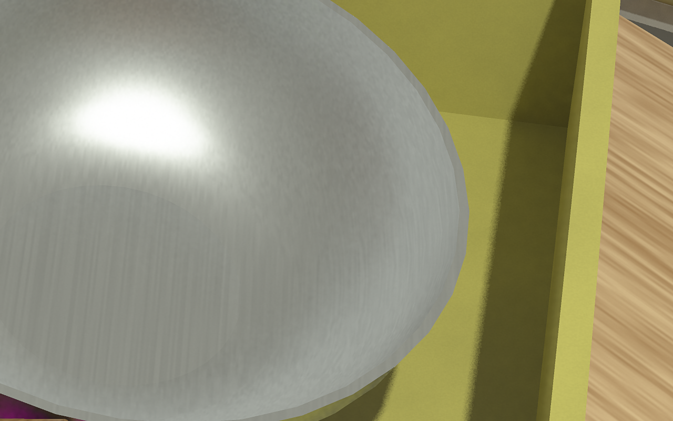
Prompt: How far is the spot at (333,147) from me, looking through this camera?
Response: 28 inches

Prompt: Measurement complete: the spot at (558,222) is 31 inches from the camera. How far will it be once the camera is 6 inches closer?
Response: 25 inches

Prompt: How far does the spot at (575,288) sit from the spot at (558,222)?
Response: 7.2 inches

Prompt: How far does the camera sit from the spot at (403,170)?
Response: 27.3 inches

